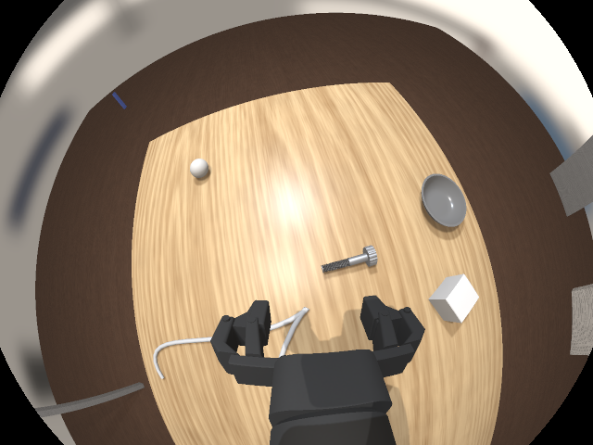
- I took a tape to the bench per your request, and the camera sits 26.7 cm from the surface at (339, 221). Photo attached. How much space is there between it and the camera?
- 26.7 cm.
